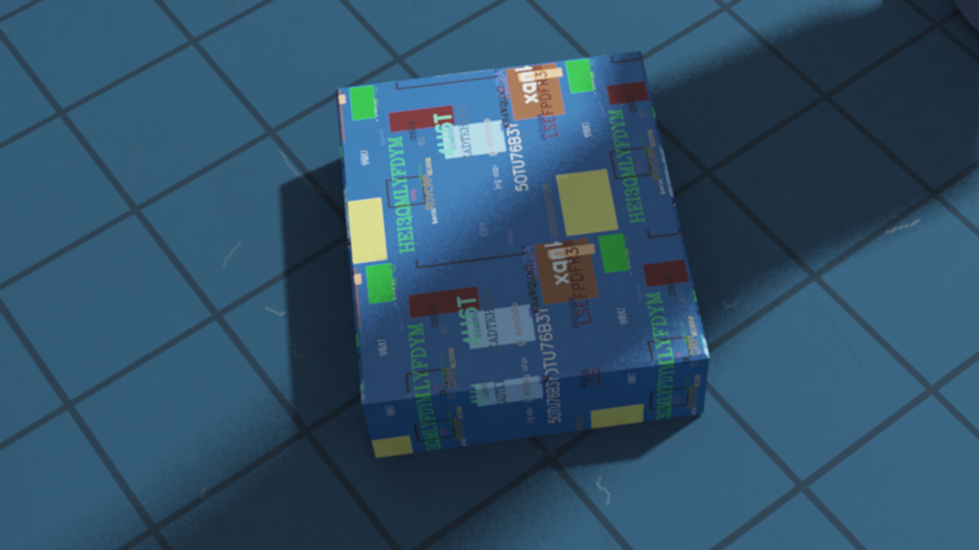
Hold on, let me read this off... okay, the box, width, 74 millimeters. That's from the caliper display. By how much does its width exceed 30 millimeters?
44 millimeters
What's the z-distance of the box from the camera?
354 millimeters
